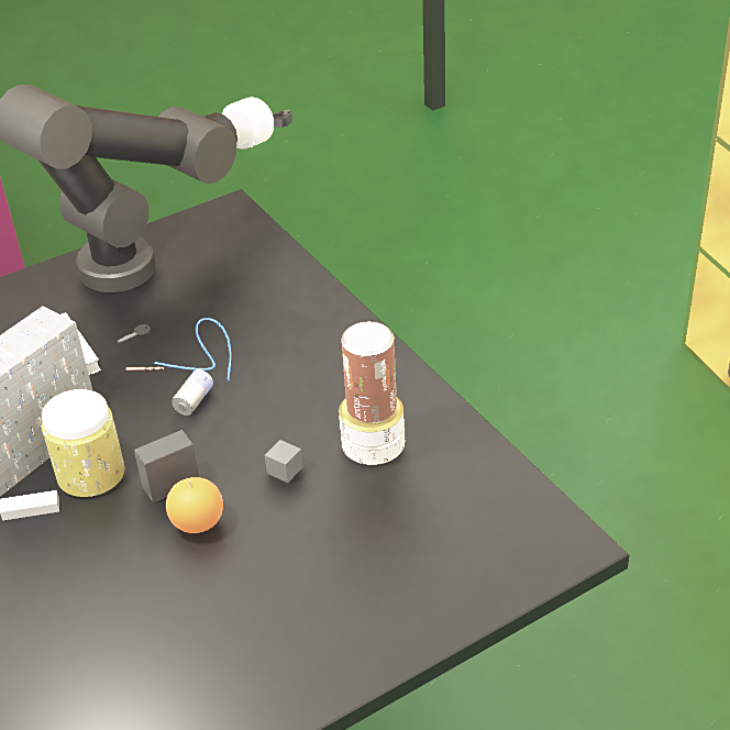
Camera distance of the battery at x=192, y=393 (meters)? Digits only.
1.9
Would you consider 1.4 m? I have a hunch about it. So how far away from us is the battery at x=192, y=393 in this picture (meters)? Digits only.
1.9
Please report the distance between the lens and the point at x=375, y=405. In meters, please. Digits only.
1.7
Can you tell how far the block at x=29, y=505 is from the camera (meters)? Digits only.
1.7
